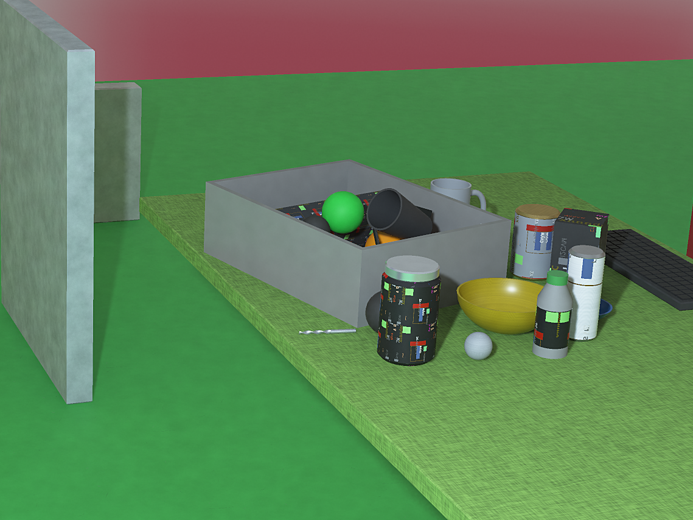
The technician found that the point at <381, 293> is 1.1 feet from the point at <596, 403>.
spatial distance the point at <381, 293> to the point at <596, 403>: 1.1 feet
